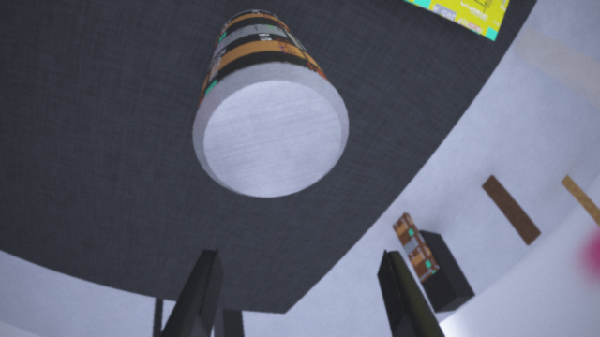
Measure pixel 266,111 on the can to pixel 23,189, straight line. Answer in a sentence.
The segment joining pixel 266,111 on the can and pixel 23,189 has a length of 12.9 inches.
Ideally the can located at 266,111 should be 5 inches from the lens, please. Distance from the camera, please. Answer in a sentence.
The camera is separated from the can located at 266,111 by 3.4 inches.
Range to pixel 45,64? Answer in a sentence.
In camera coordinates, pixel 45,64 has a depth of 6.3 inches.
